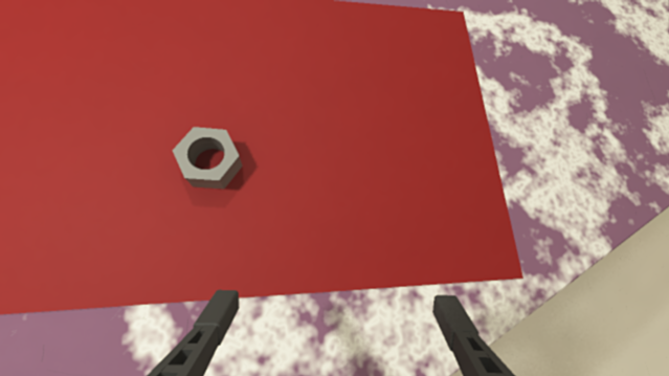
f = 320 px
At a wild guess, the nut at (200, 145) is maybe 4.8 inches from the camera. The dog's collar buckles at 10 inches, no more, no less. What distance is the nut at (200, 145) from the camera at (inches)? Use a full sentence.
The depth of the nut at (200, 145) is 9.1 inches.
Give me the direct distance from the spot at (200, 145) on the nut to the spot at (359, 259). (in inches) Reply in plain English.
Straight-line distance, the spot at (200, 145) on the nut to the spot at (359, 259): 5.7 inches.
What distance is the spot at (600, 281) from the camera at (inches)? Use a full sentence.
The camera is separated from the spot at (600, 281) by 44 inches.
